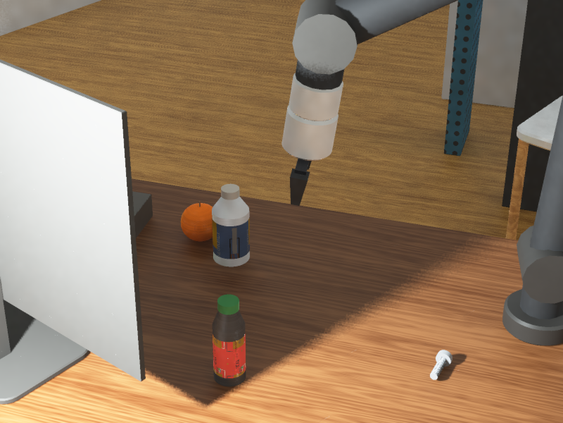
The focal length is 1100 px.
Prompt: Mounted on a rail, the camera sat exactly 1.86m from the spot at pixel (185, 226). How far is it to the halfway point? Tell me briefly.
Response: That would be 0.93m.

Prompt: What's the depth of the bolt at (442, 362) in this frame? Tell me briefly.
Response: Depth: 1.58m.

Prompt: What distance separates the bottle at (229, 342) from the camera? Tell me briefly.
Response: It's 1.52m away.

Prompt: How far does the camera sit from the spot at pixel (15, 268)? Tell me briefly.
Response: 1.5m from the camera.

